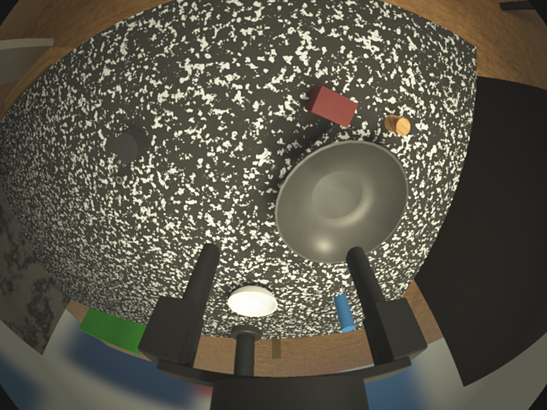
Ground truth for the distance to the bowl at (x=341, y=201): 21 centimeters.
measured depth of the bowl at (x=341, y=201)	21 centimeters
